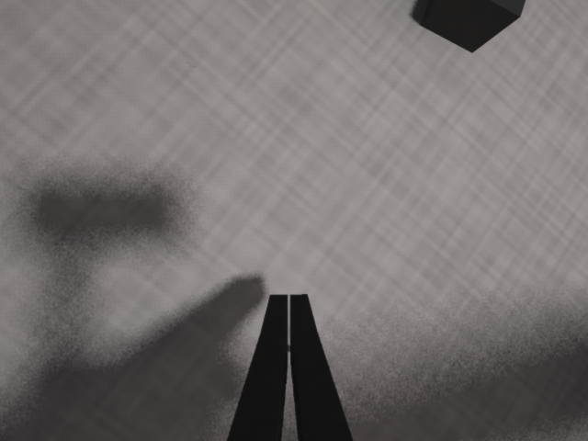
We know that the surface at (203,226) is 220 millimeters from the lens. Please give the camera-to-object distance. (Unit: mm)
220

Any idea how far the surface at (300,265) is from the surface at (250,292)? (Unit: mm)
35

